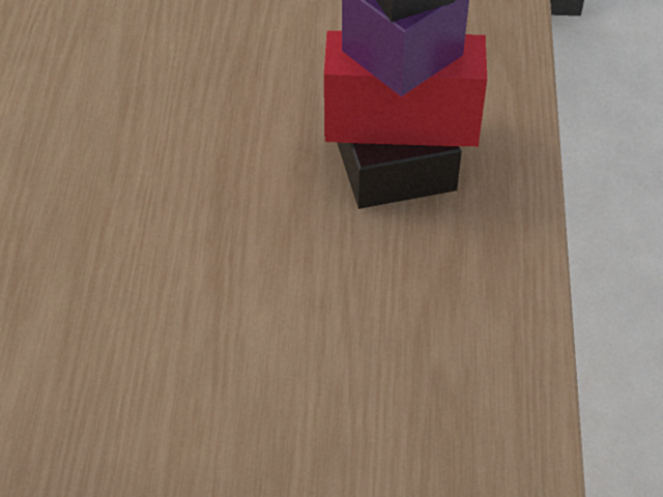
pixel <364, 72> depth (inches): 24
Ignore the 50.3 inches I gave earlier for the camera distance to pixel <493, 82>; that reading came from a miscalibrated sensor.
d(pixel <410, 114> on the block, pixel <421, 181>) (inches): 1.8
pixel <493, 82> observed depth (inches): 28.5
